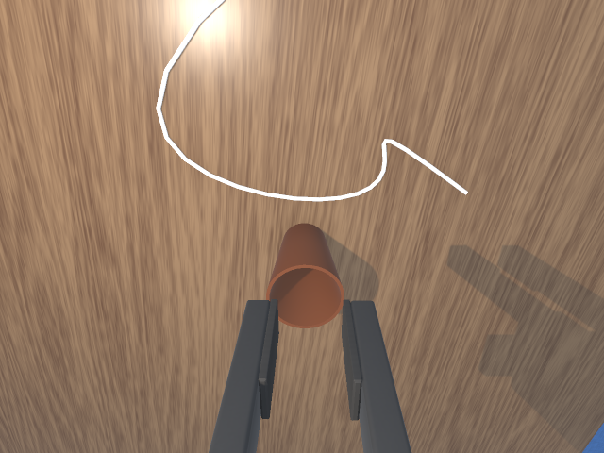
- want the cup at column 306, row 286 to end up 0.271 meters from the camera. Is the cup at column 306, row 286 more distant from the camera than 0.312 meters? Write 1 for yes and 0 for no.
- 1
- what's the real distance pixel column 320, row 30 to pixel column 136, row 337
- 0.424 meters
